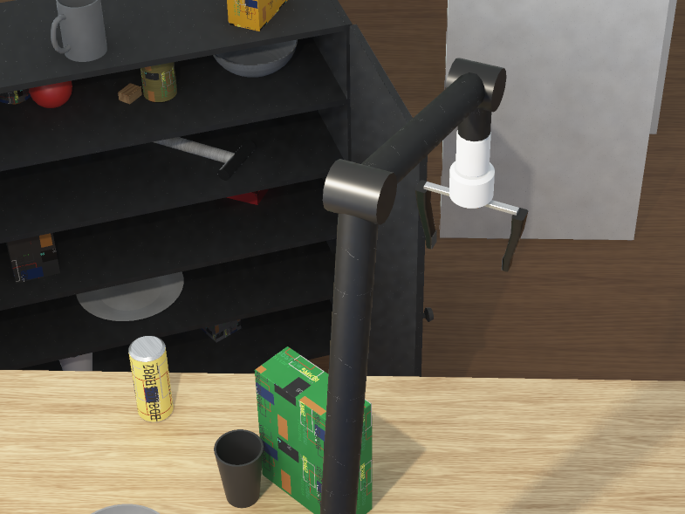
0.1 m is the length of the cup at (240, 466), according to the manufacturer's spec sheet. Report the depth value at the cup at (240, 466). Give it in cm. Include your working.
True span = 10.0 cm, as given
Opposite edges: (238, 429), (238, 507)
Span in pixels = 507 - 429 = 78 px
Focal length ≈ 1450 px
Distance from the camera = focal length · true span / span in pixels = 1450 · 10.0 / 78 = 185.9 cm
